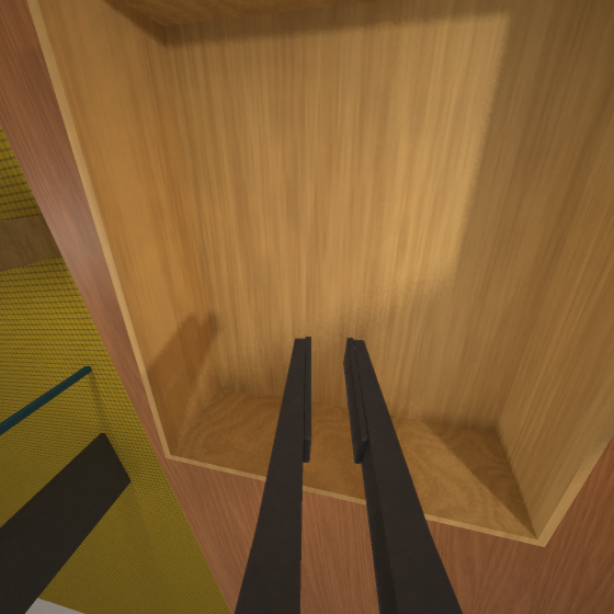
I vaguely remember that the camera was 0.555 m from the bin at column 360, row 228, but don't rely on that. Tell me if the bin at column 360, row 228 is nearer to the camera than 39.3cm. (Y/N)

Y

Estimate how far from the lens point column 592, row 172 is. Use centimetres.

That's 17.1cm.

